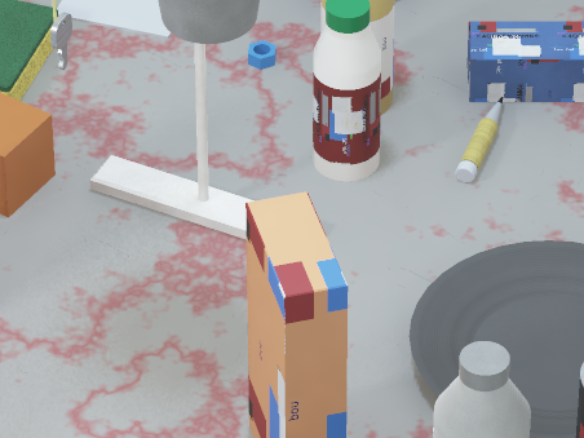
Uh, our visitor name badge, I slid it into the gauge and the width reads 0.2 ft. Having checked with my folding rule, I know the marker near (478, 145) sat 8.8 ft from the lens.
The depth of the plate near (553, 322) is 8.4 ft.
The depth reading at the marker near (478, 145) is 8.8 ft.
